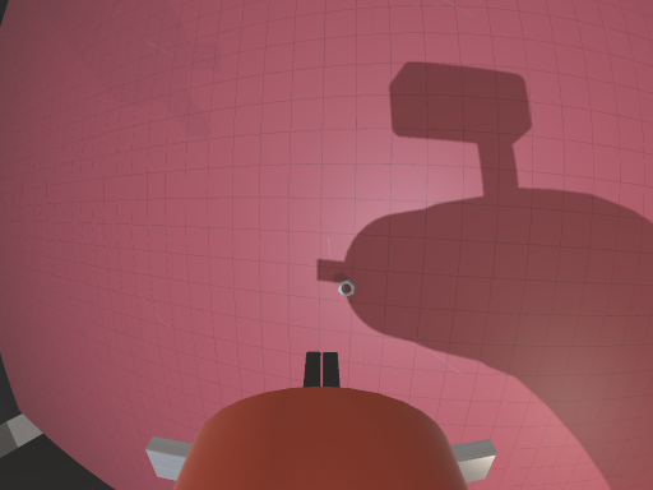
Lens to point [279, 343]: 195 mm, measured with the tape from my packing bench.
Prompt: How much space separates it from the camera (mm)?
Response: 195 mm

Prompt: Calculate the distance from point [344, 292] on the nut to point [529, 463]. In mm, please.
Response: 170 mm

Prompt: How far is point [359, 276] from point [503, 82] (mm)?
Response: 127 mm

